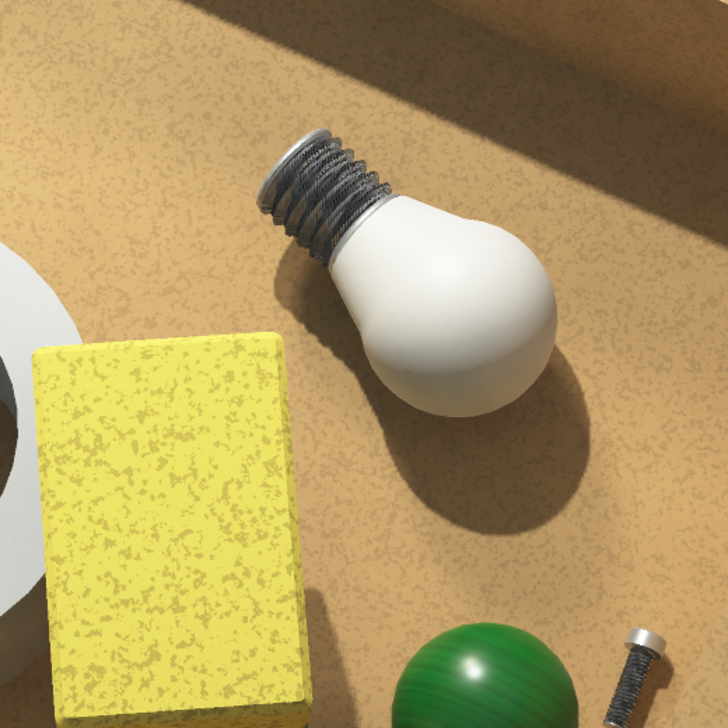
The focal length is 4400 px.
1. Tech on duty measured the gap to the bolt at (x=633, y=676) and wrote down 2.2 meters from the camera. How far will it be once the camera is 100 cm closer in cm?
120 cm
